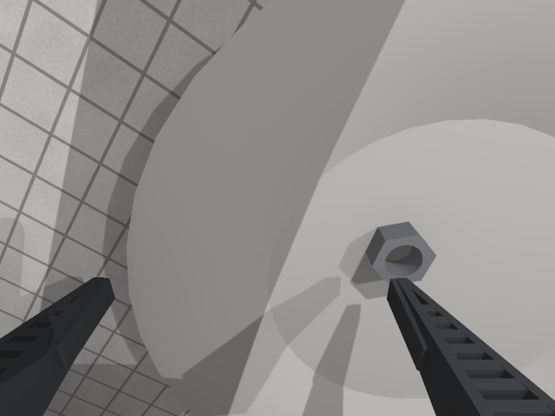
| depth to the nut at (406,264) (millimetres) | 121 |
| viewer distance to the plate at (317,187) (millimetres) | 114 |
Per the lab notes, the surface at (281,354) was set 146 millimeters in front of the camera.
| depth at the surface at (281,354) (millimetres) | 146 |
